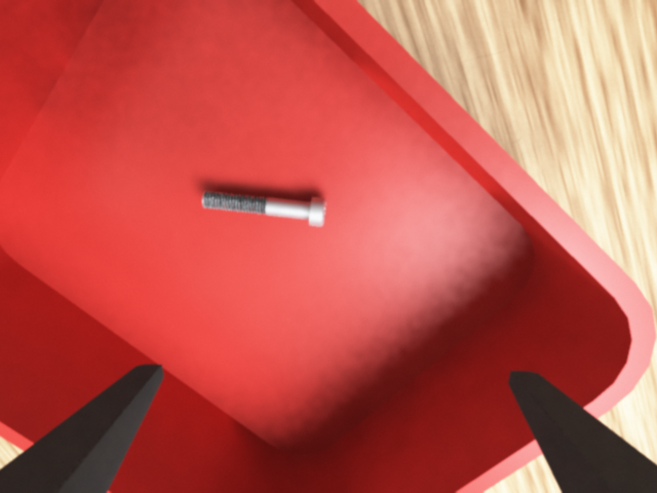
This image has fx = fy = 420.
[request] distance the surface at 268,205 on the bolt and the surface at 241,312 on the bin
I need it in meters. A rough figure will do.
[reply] Roughly 0.06 metres in a straight line.
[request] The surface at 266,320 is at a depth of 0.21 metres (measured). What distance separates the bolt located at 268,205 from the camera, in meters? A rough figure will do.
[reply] The camera is 0.18 metres from the bolt located at 268,205.
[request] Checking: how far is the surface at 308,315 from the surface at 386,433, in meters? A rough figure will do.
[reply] Straight line: 0.07 metres.
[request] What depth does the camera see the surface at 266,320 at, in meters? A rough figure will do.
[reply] According to the information above, 0.21 metres.
